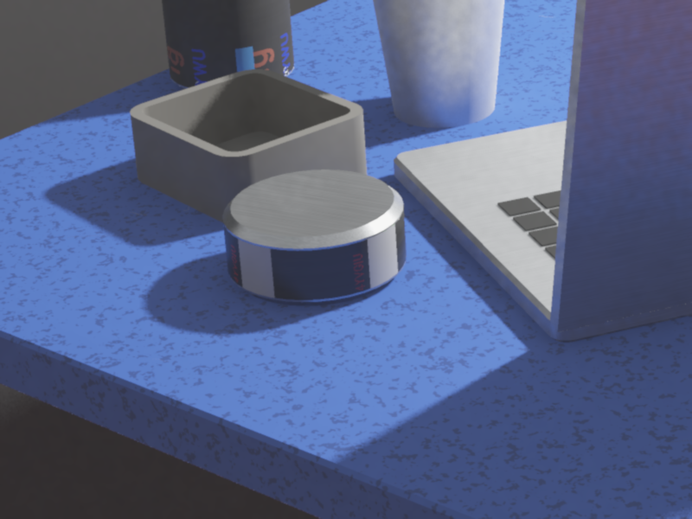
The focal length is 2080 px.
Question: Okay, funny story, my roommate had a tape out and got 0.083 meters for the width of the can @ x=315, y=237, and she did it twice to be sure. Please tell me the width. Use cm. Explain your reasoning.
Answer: Actual size = 8.3 cm (from the question)
No estimate is needed, so the answer is 8.3 cm.
